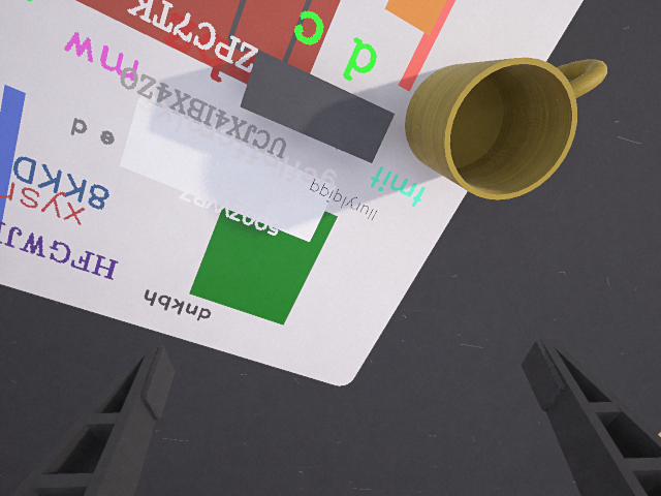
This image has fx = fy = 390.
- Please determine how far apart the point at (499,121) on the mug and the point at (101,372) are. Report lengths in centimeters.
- About 37.8 centimetres apart.
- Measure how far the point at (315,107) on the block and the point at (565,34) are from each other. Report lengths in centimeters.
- About 18.2 centimetres apart.
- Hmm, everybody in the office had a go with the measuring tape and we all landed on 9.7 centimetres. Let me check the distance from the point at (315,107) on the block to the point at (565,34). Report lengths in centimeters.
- It's 9.7 centimetres, as stated.
